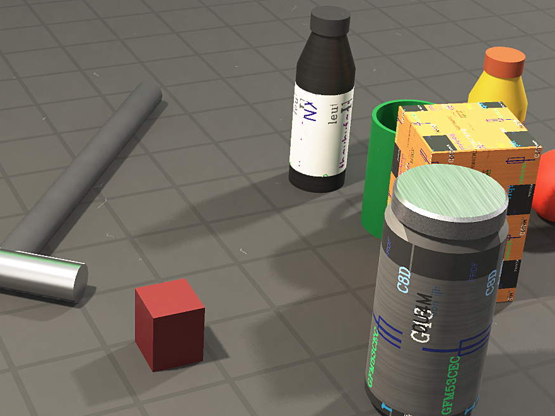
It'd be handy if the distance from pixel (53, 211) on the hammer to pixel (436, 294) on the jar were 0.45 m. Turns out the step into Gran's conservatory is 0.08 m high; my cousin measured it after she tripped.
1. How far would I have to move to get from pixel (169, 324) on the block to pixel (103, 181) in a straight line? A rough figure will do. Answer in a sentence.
Going straight from pixel (169, 324) on the block to pixel (103, 181) covers 0.25 m.
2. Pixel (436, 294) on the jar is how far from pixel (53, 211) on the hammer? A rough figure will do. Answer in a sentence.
As the crow flies, pixel (53, 211) on the hammer to pixel (436, 294) on the jar is 0.32 m.
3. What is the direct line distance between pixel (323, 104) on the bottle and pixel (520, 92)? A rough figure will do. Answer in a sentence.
The vector from pixel (323, 104) on the bottle to pixel (520, 92) has a length of 0.15 m.
